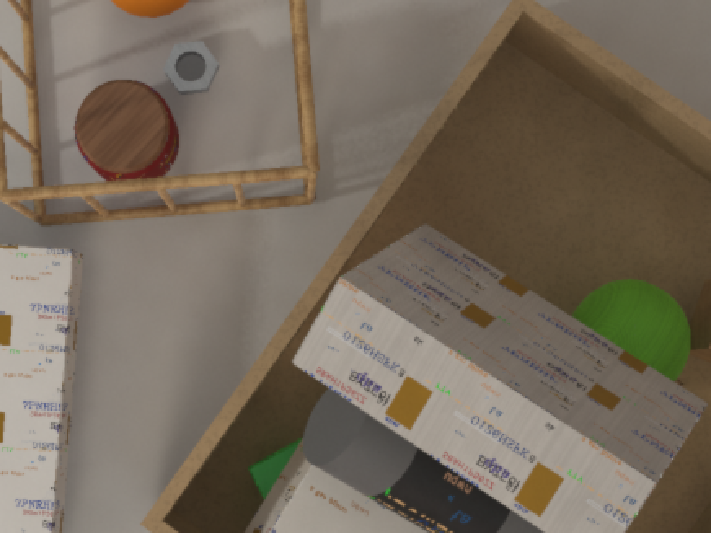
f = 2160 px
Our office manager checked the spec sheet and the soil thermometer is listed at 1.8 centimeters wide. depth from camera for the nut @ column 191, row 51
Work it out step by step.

Actual span ≈ 3.1 cm
Opposite edges: (171, 82), (210, 54)
Span in pixels = √((210 - 171)² + (82 - 54)²) = 48 px
Depth = focal length × actual span / span in pixels = 2160 × 3.1 / 48 = 139.5 cm
